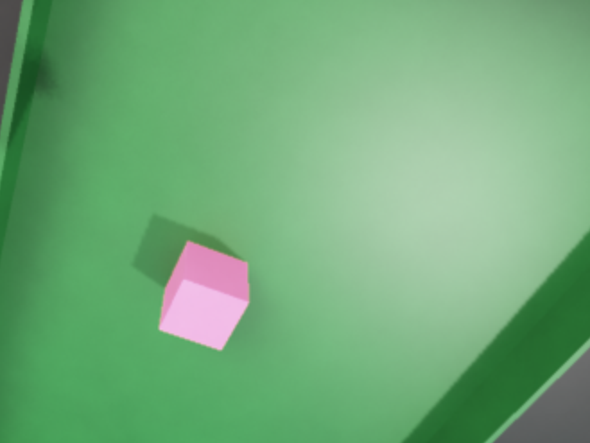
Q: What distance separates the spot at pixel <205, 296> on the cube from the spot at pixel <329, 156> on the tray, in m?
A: Between the spot at pixel <205, 296> on the cube and the spot at pixel <329, 156> on the tray, the distance is 0.057 metres.
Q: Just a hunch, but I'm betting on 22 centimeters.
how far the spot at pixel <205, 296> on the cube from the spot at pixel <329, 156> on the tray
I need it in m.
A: From the spot at pixel <205, 296> on the cube to the spot at pixel <329, 156> on the tray it is 0.057 metres.
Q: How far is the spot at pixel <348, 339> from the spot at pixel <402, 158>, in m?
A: Between the spot at pixel <348, 339> and the spot at pixel <402, 158>, the distance is 0.073 metres.
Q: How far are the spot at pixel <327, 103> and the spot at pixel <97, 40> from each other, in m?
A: The distance from the spot at pixel <327, 103> to the spot at pixel <97, 40> is 0.067 metres.
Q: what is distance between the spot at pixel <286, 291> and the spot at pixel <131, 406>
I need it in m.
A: Measured in 3D, the distance from the spot at pixel <286, 291> to the spot at pixel <131, 406> is 0.085 metres.
